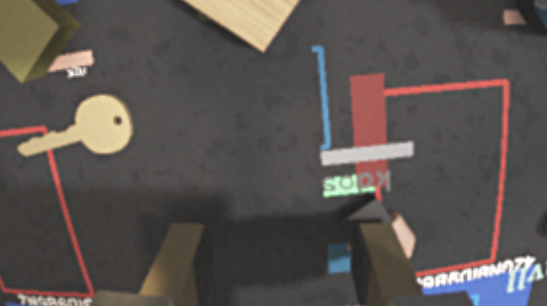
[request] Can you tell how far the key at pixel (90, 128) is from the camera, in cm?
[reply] 16.5 cm.
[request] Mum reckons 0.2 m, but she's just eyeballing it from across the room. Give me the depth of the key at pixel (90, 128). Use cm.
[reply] 16.5 cm.
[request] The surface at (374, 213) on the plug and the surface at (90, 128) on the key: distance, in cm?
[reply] 12 cm.
